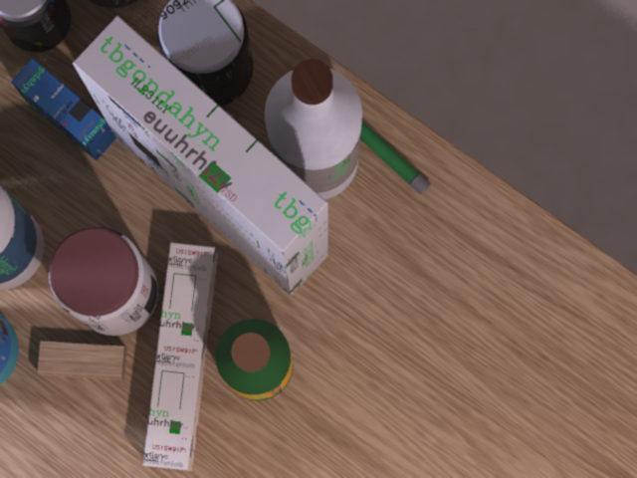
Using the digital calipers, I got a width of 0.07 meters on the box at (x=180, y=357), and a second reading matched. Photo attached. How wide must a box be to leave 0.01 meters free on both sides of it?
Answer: 0.09 meters
